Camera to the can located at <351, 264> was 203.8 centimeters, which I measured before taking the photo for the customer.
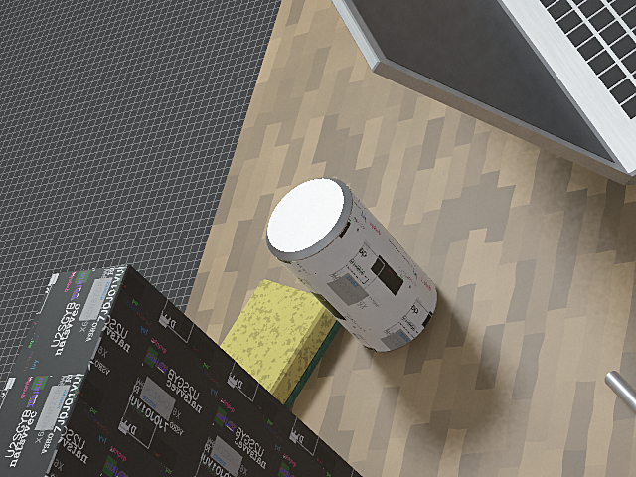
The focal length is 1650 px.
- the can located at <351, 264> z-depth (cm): 203.8
